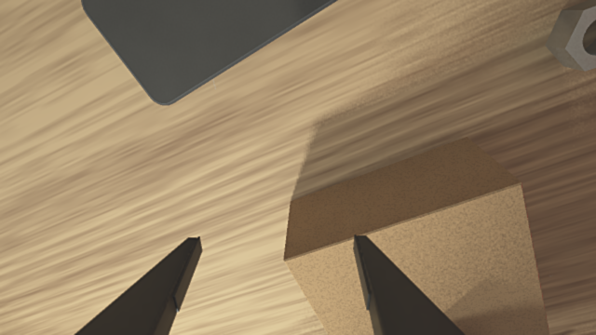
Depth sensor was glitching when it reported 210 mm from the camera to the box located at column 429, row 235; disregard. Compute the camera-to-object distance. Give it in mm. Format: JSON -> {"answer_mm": 172}
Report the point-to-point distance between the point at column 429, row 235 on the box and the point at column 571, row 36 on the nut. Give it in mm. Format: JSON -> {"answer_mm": 127}
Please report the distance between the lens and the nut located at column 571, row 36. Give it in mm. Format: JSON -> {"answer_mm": 170}
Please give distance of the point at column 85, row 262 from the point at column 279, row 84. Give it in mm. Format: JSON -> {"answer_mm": 227}
